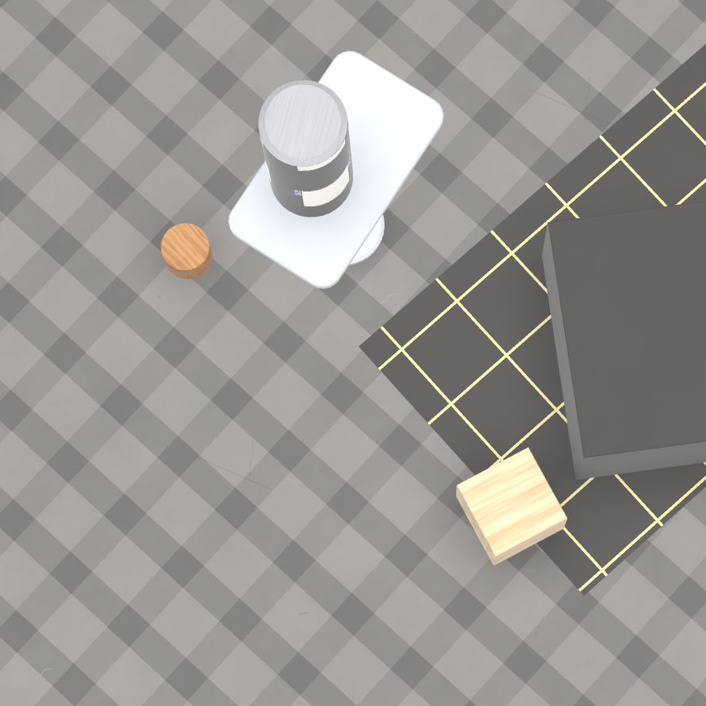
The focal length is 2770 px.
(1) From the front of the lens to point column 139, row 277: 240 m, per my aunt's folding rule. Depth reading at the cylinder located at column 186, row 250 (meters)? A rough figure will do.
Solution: 1.9 m
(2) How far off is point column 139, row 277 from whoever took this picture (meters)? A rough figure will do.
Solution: It looks closer to 1.9 m, so I'd double-check that 240 m.
